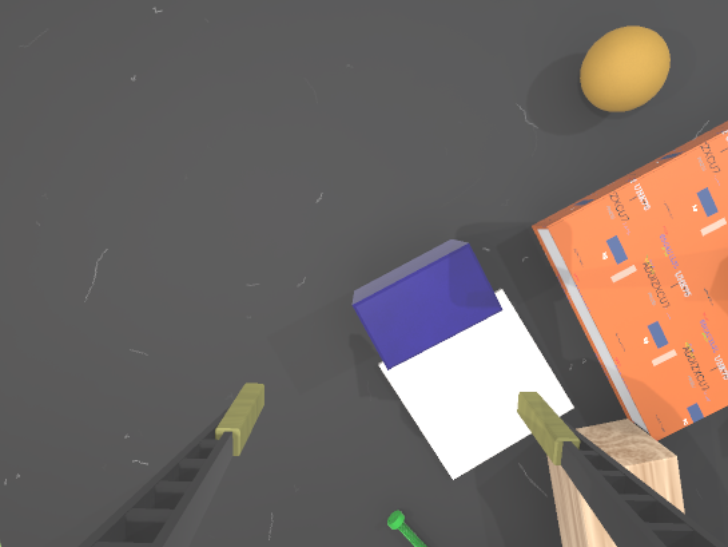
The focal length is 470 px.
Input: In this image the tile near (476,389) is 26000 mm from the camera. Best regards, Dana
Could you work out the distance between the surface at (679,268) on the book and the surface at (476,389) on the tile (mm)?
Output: 134 mm
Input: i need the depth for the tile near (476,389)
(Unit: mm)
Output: About 295 mm, going by the photo. Is 26000 mm a typo?
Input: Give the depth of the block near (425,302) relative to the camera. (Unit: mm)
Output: 240 mm
